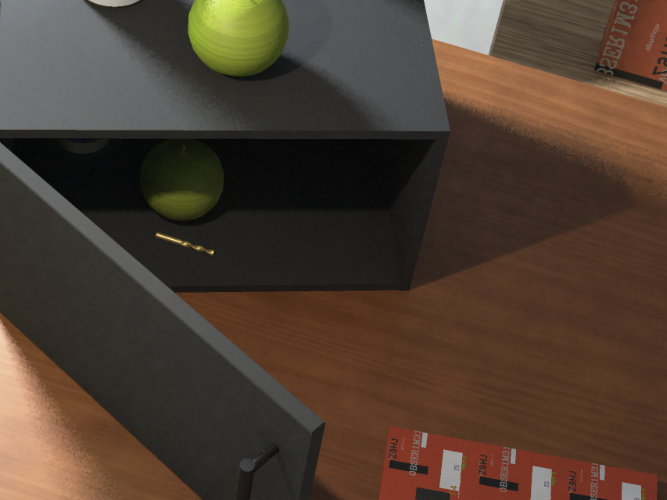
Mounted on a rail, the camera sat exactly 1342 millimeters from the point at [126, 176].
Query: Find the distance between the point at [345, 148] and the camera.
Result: 1394 millimeters.
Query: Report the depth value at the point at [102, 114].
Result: 1124 millimeters.
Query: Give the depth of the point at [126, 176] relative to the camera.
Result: 1342 millimeters.
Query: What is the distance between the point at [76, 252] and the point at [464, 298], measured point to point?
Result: 381 millimeters.
